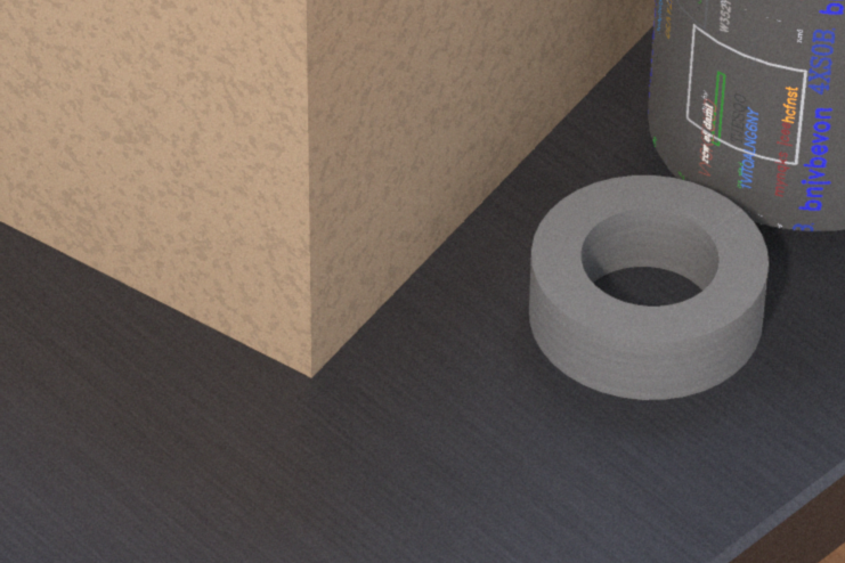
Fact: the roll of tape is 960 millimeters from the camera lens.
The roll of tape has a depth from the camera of 960 millimeters.
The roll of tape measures 57 millimeters across.
